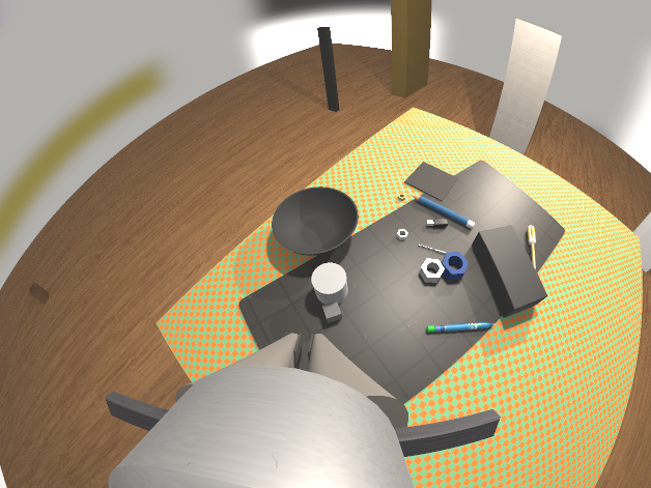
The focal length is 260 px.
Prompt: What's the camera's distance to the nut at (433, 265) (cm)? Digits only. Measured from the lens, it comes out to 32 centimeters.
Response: 32

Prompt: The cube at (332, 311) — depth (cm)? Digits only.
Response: 29.2

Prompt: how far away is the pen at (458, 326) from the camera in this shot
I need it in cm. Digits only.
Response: 26.9

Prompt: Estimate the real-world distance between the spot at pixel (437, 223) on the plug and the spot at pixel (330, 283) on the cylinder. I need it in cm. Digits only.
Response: 18.5

